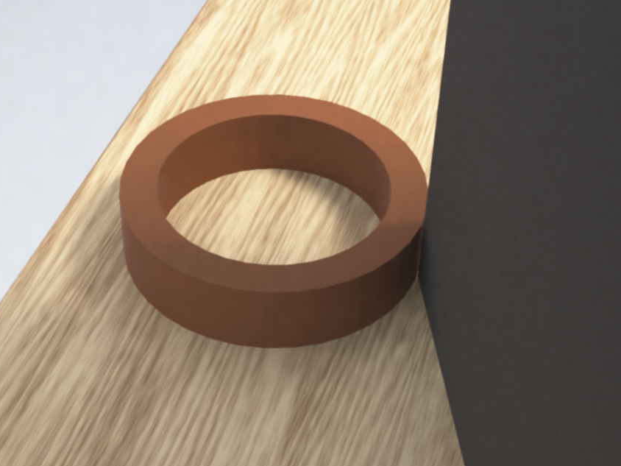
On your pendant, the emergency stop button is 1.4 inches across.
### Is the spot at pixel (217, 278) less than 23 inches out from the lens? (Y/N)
Y

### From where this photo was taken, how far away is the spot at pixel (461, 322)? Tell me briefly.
Roughly 14.7 inches from the viewpoint.

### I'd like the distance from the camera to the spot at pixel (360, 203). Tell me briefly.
Its depth is about 18.2 inches.

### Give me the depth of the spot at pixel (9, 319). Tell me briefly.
About 16.4 inches.

